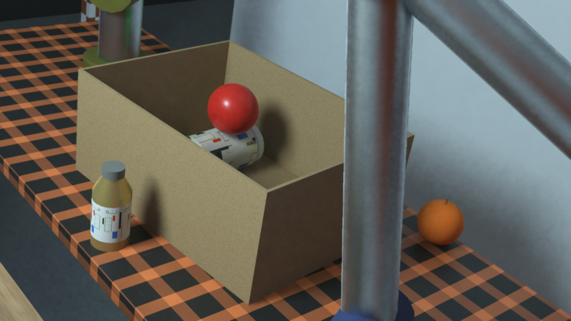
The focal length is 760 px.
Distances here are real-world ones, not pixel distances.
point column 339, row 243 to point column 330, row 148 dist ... 192 mm
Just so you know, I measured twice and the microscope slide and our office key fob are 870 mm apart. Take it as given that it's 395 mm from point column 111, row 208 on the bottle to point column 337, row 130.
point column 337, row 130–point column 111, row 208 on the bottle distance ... 395 mm
